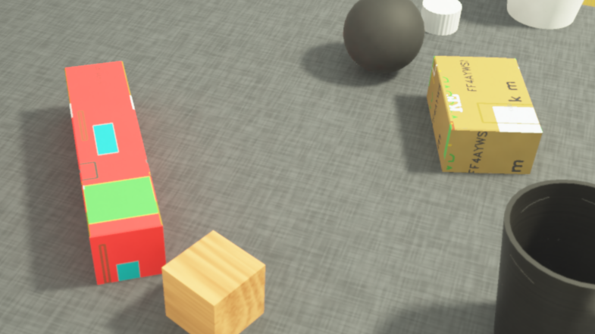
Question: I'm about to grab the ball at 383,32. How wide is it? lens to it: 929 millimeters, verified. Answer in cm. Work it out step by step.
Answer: Distance from the camera ≈ 92.9 cm (your figure)
Edge pixels: (354, 61), (412, 3)
Size in pixels = √((412 − 354)² + (61 − 3)²) = 82 px
Focal length ≈ 840 px
True size = distance from the camera × size in pixels / focal length = 92.9 × 82 / 840 = 9.1 cm
